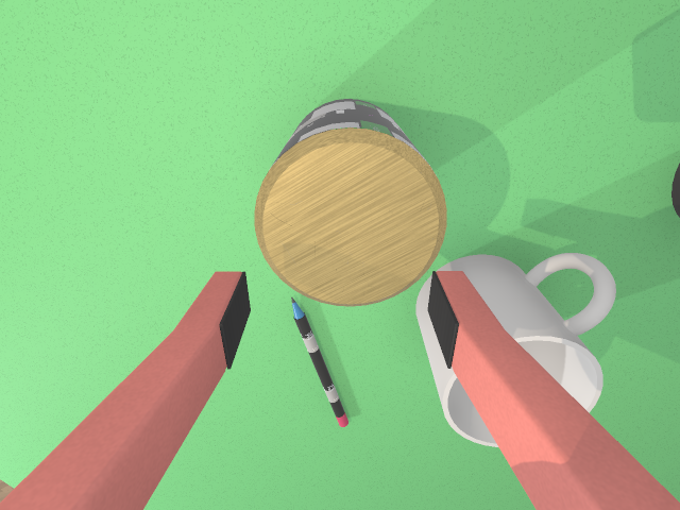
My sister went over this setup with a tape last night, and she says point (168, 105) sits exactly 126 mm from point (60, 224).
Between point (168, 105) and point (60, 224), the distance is 126 mm.
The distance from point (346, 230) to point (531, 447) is 96 mm.
